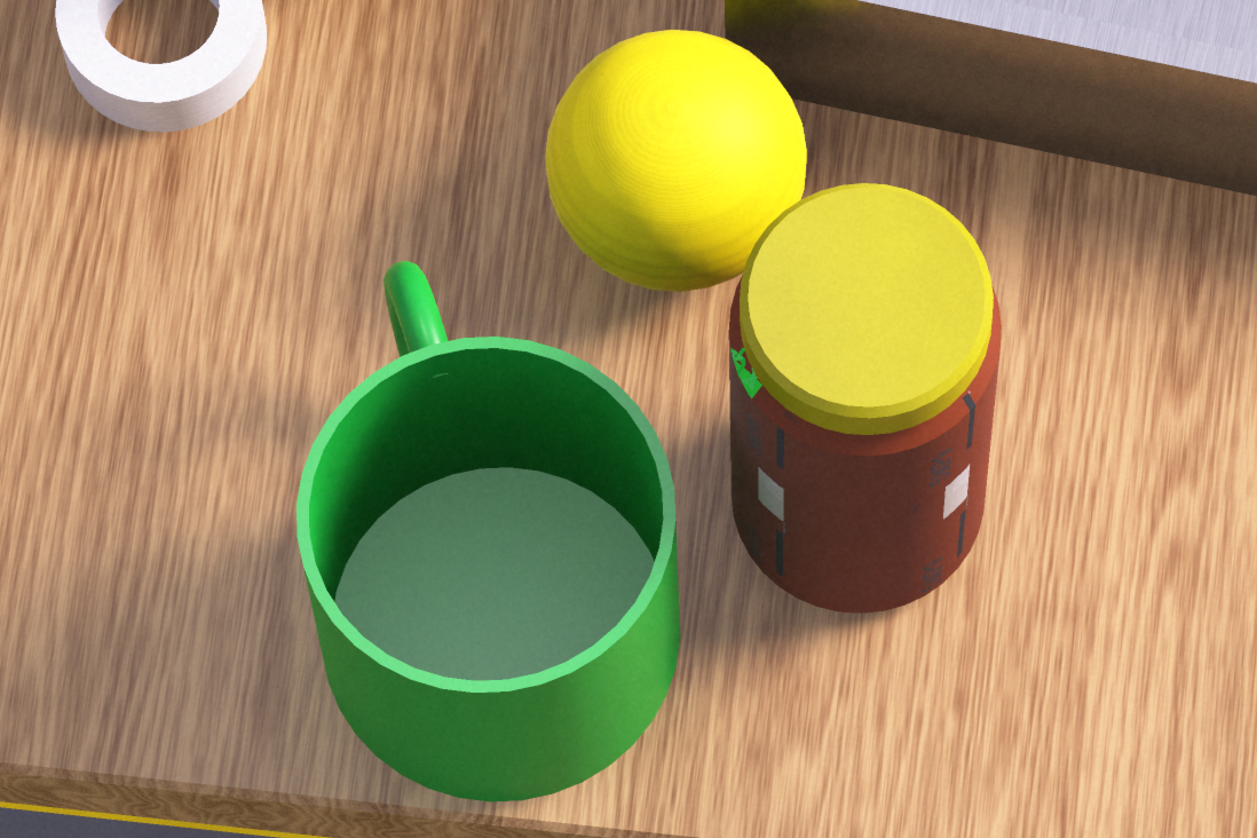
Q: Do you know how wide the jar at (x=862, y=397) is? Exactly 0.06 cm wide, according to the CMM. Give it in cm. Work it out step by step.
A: 0.06 cm can't be right, so I'll go by the picture.
Depth ~ 142.0 cm
Edge pixels: (729, 398), (994, 398)
Apparent span = 994 - 729 = 265 px
Focal length ~ 5970 px
True span = depth * apparent span / focal length = 142.0 * 265 / 5970 = 6.3 cm
